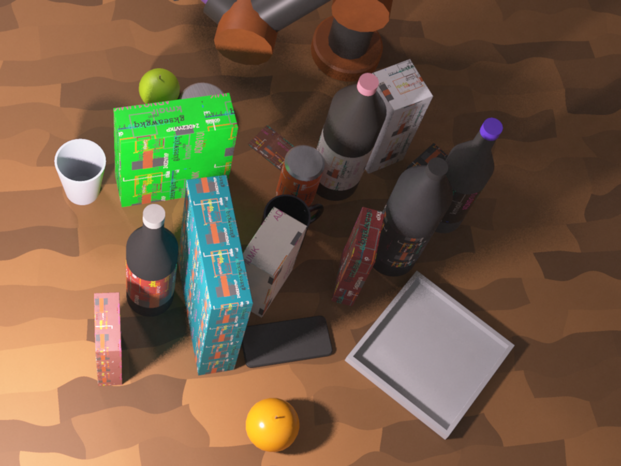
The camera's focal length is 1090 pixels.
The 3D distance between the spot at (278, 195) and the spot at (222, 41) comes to 0.27 metres.
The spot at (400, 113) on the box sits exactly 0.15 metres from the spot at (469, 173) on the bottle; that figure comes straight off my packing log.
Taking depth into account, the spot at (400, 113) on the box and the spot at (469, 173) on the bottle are 0.15 metres apart.
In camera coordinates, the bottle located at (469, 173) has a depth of 1.74 metres.
